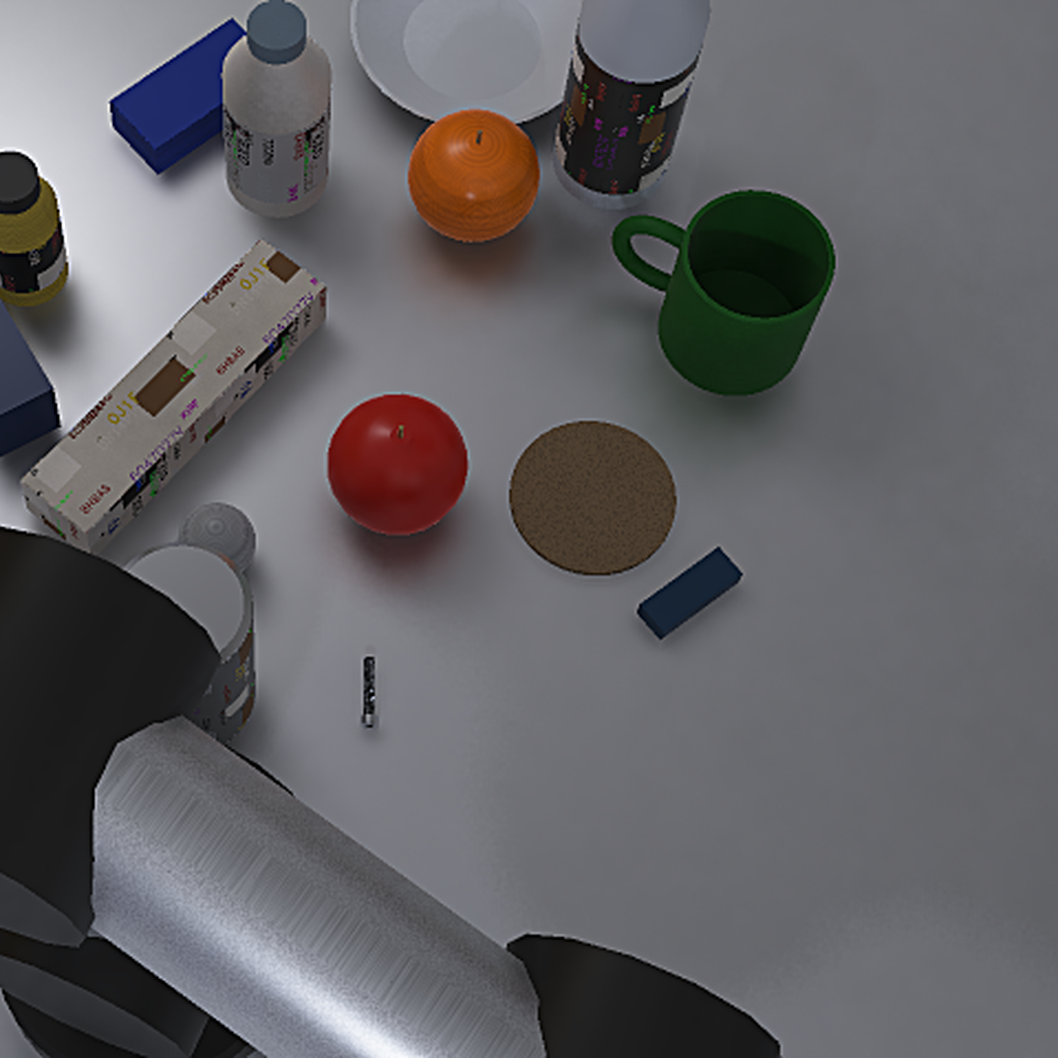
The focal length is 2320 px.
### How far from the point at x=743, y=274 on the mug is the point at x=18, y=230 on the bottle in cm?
39.2 cm or so.

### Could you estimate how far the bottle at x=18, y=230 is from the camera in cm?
It's about 118.8 cm away.

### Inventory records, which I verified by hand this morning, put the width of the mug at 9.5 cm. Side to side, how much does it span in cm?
9.5 cm

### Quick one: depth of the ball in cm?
That's 116.2 cm.

